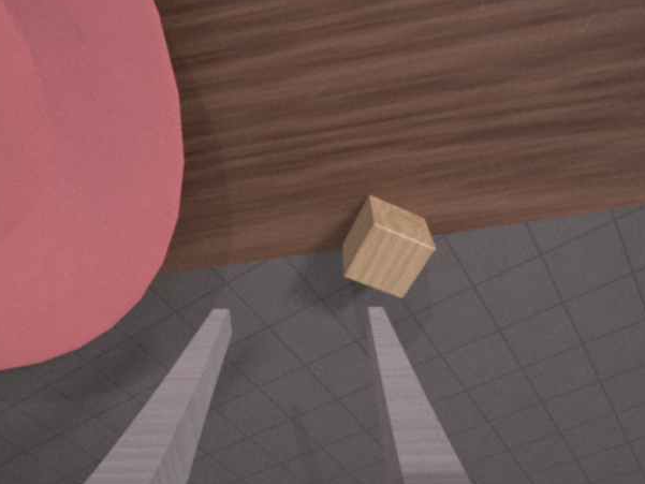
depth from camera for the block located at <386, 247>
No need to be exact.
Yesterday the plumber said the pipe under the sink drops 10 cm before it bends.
16 cm.
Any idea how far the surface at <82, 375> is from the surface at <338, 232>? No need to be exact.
17 cm.
